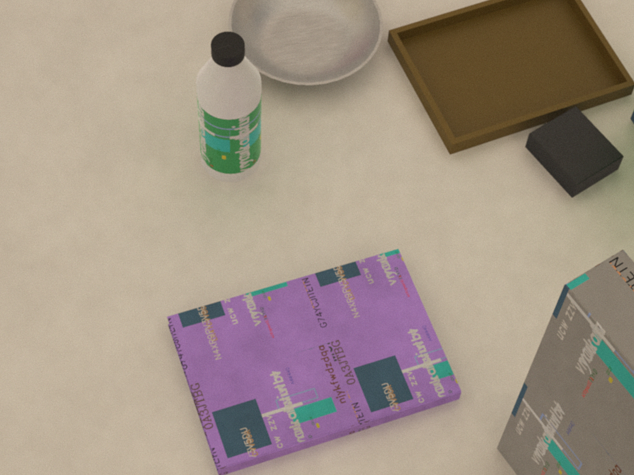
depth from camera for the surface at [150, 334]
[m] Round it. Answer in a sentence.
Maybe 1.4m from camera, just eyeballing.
Along the camera's viewing axis, the surface at [150, 334] is 1.25m out.
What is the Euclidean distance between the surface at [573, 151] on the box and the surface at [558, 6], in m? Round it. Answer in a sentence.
As the crow flies, the surface at [573, 151] on the box to the surface at [558, 6] is 0.21m.
